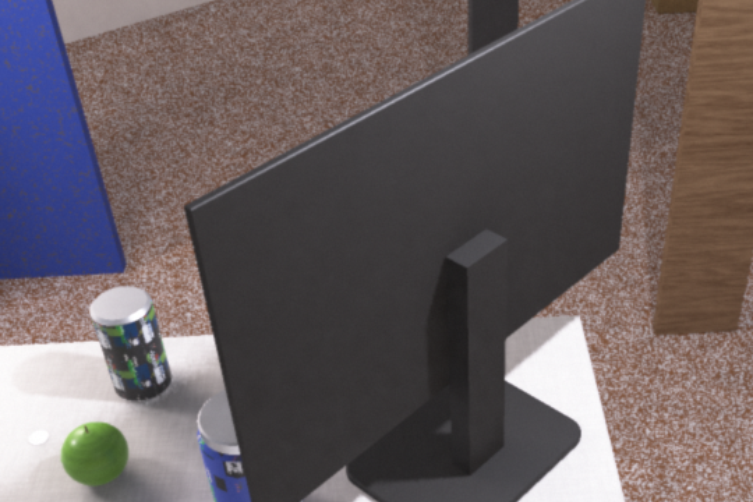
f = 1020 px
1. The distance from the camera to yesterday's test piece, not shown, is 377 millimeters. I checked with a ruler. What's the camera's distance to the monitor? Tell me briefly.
Roughly 872 millimeters.
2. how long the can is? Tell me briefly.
Around 131 millimeters long.
